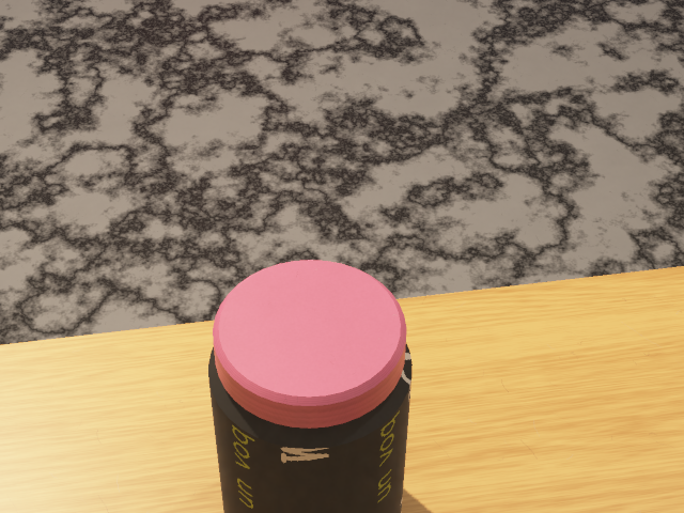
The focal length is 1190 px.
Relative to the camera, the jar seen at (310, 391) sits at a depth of 359 mm.
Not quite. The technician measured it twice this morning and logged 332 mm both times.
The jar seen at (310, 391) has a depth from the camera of 332 mm.
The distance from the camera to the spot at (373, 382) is 336 mm.
